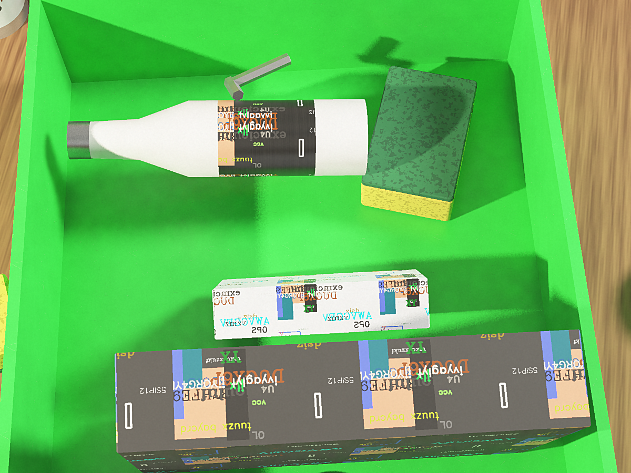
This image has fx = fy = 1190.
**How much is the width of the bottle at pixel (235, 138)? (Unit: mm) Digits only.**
59

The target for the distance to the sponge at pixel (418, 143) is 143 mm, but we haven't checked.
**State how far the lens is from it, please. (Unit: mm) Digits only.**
964

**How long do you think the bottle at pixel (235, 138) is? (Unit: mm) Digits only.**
231

